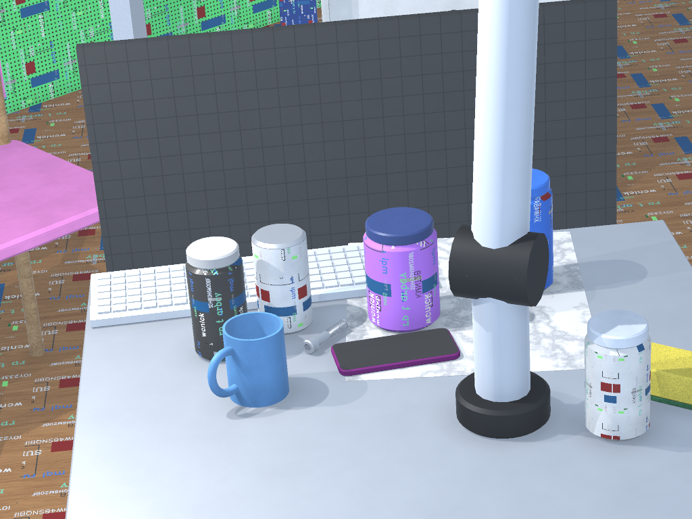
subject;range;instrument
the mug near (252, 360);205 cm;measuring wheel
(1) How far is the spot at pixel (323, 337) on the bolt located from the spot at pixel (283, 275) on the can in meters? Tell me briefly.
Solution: Straight line: 0.09 m.
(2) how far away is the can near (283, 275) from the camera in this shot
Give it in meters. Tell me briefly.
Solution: That's 2.2 m.
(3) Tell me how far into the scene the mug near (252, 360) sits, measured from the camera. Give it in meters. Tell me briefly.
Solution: It's 2.05 m.
